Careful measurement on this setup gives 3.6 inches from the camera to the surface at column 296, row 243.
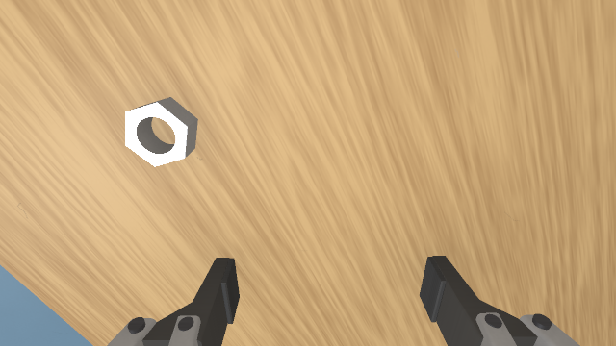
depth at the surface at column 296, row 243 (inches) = 3.6
